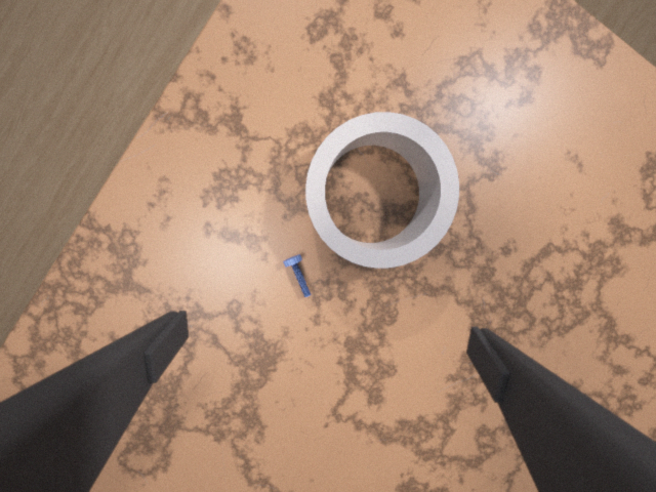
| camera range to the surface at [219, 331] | 11.2 in. |
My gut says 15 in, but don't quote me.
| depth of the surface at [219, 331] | 11.2 in. |
